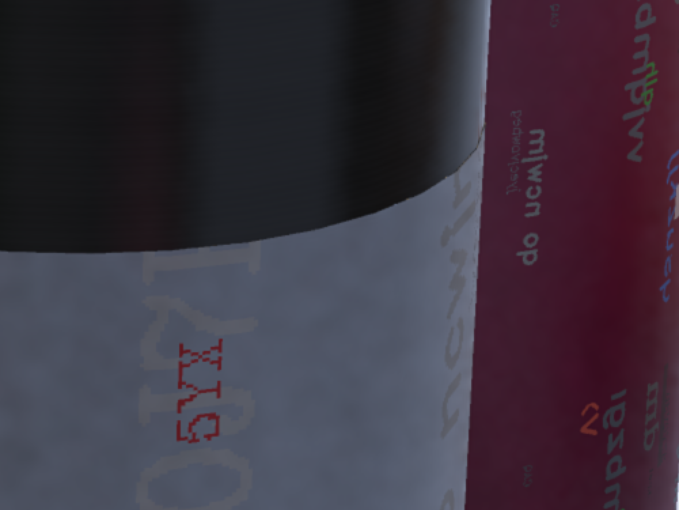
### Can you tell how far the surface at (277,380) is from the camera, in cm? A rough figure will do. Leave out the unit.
35

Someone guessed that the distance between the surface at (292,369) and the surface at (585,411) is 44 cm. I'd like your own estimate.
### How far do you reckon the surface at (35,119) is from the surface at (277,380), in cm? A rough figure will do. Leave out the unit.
3

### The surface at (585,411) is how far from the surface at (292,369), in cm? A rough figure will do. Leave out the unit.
17

